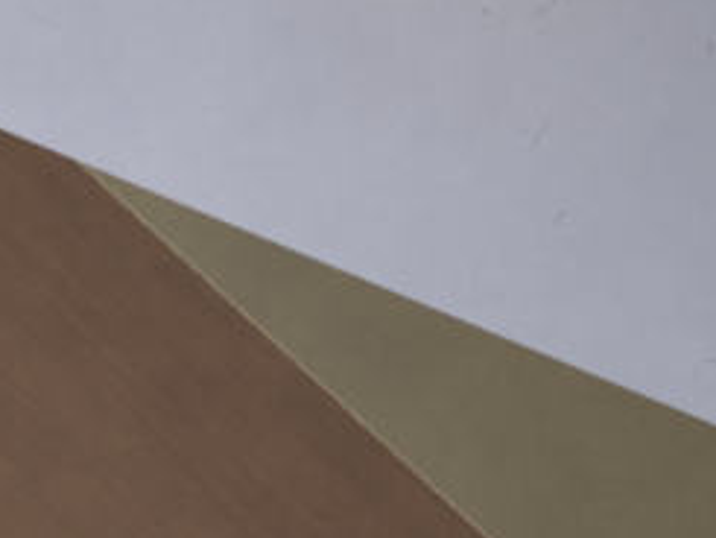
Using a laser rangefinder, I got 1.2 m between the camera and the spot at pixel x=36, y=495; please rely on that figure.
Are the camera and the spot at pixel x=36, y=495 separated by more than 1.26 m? nope
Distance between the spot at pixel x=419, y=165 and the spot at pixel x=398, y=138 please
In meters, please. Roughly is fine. roughly 0.01 m
